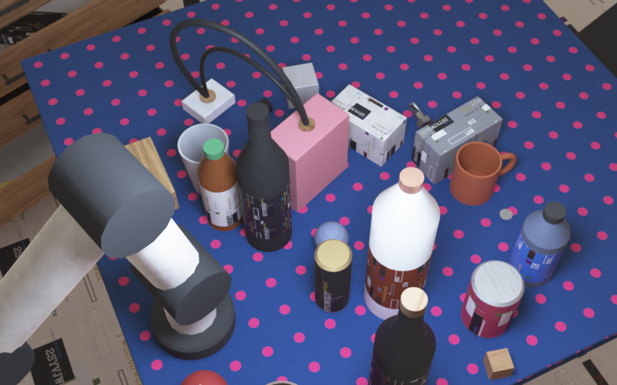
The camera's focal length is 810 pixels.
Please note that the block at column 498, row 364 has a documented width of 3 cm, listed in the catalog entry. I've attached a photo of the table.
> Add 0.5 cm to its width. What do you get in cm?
It works out to 3.5 cm.
